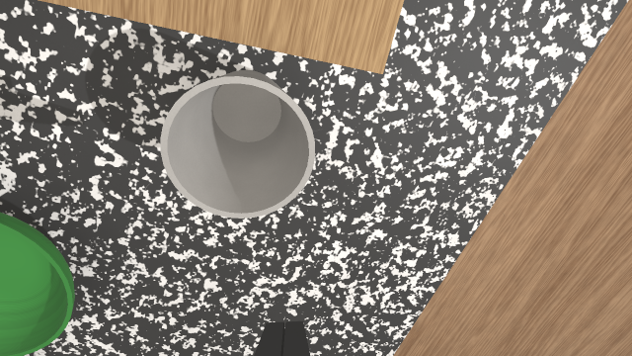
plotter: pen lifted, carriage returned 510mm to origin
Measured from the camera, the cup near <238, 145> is 240mm away.
